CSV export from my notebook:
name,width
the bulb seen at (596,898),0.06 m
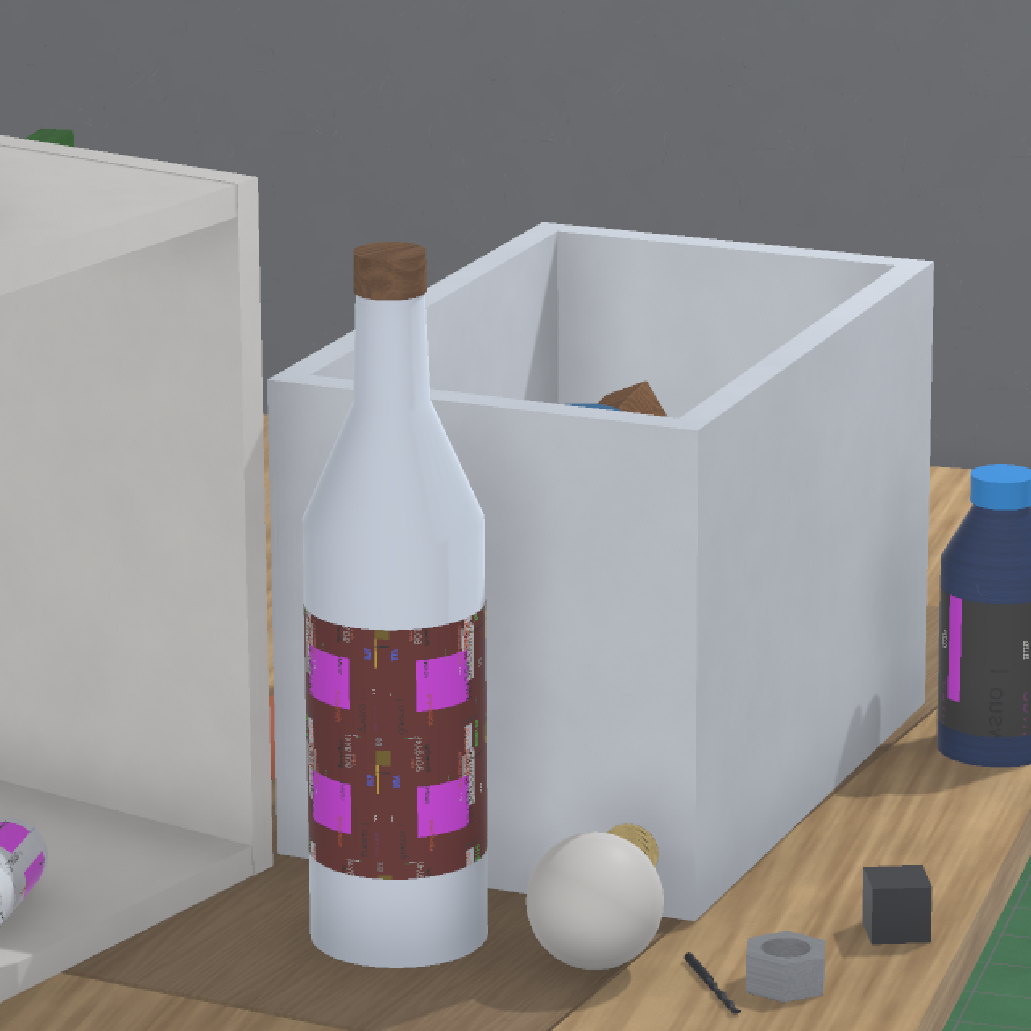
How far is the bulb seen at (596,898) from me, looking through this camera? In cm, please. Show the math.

Real size ≈ 6.0 cm (as stated)
Endpoints: (526, 906), (662, 890)
Size in the image = √((662 − 526)² + (906 − 890)²) = 137 px
Focal length ≈ 4840 px
Distance from the camera = focal length × real size / size in the image = 4840 × 6.0 / 137 = 212.0 cm
